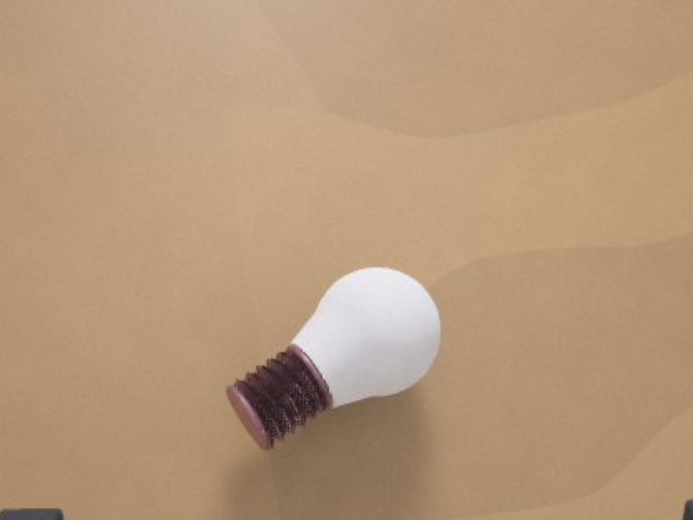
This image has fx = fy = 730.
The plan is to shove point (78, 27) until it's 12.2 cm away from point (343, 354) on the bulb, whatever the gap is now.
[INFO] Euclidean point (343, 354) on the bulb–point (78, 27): 12.1 cm
